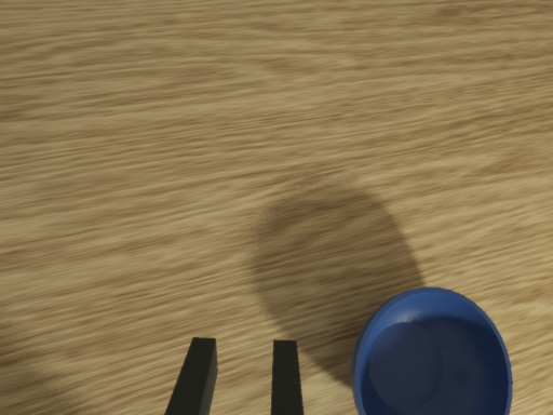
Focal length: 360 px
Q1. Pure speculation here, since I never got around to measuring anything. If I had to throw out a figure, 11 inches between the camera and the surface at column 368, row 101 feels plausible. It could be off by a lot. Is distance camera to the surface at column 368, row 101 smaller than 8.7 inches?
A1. Nope

